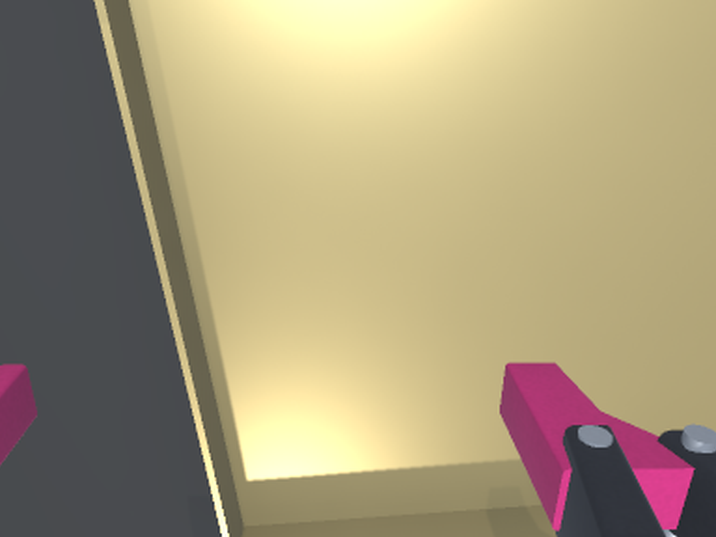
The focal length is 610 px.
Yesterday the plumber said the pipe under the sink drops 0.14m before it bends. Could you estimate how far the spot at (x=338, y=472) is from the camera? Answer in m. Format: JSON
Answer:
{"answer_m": 0.201}
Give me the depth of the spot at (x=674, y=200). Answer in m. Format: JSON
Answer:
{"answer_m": 0.17}
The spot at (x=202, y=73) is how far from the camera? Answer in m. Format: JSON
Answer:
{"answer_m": 0.156}
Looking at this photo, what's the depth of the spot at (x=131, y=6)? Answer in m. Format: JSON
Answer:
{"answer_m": 0.15}
